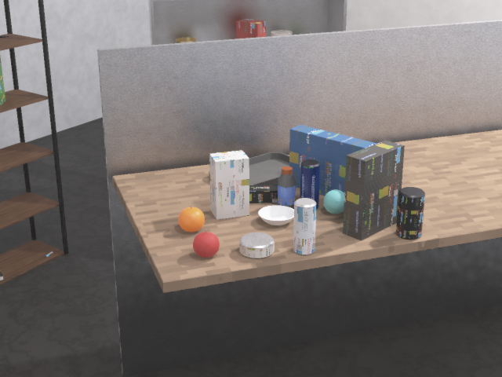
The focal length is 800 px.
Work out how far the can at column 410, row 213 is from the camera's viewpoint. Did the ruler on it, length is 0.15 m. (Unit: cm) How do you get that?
Real size = 15.0 cm (as stated)
Edges: (408, 239), (412, 187)
Apparent size = √((412 - 408)² + (239 - 187)²) = 52 px
Distance = focal length · real size / apparent size = 800 · 15.0 / 52 = 230.8 cm
